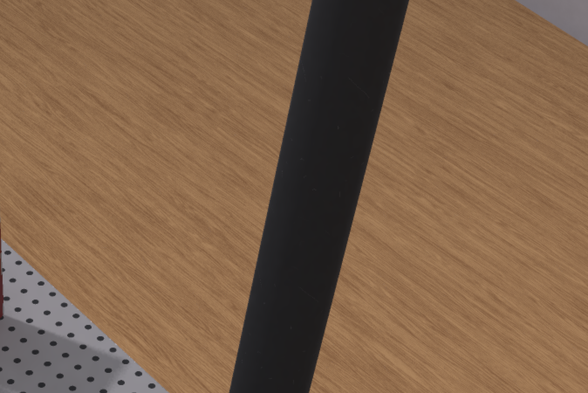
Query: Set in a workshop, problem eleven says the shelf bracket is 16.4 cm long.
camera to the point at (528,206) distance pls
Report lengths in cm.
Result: 280.4 cm
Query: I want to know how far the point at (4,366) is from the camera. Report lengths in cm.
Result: 102.6 cm
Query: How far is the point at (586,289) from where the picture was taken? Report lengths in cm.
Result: 259.9 cm
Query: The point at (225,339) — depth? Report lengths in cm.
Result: 238 cm
